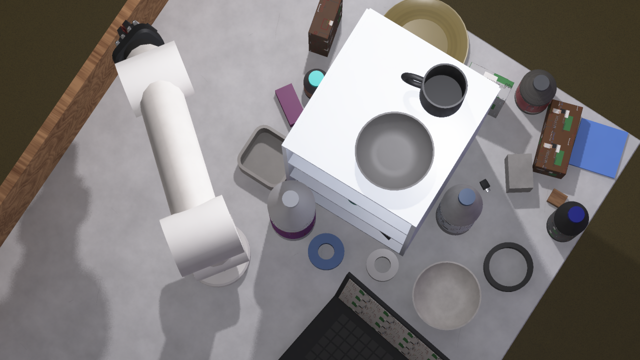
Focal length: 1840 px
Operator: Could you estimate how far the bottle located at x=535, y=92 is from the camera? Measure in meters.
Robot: 3.5
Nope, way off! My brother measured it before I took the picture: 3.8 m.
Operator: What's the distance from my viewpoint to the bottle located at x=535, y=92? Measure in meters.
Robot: 3.8
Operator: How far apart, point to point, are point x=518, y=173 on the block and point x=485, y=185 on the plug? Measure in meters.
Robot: 0.1
